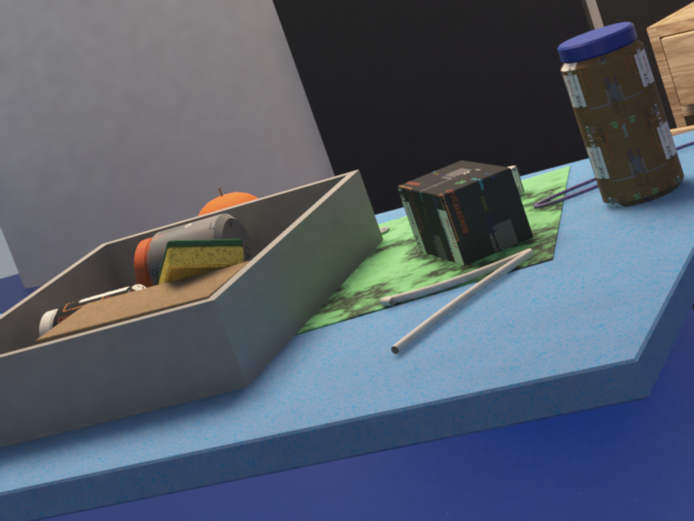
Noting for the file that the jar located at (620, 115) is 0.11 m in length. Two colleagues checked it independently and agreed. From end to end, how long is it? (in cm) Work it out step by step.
Actual size ≈ 11.0 cm (your figure)
Answer: 11.0 cm
